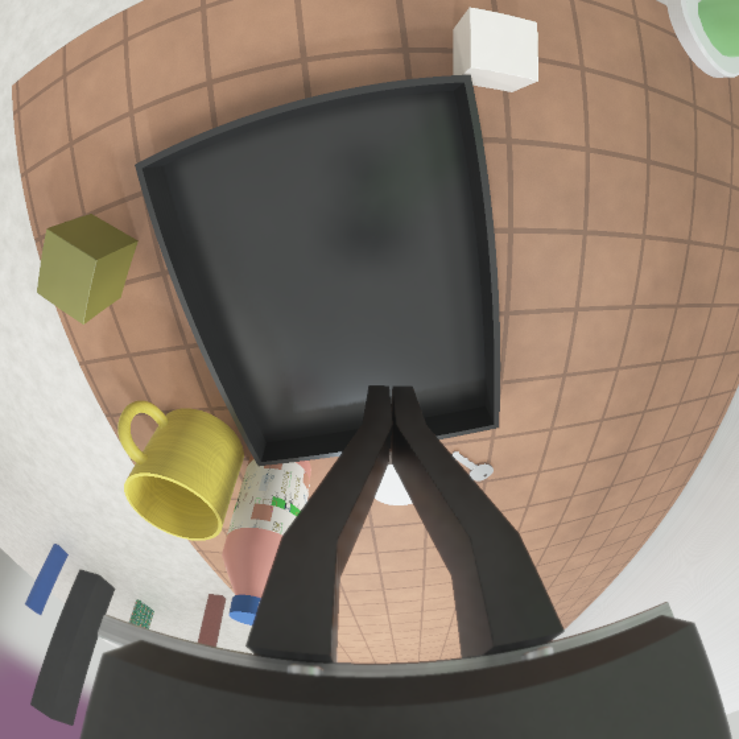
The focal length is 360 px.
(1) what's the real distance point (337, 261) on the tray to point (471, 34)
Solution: Straight line: 15.8 centimeters.
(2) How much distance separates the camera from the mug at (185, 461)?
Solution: That's 23.4 centimeters.
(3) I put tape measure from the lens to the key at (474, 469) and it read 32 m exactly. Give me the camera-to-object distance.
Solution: 32 m can't be right. It looks like about 32 centimeters.
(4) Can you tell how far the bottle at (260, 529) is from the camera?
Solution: About 22.5 centimeters.
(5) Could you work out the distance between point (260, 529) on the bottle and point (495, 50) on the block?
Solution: Straight line: 32.4 centimeters.
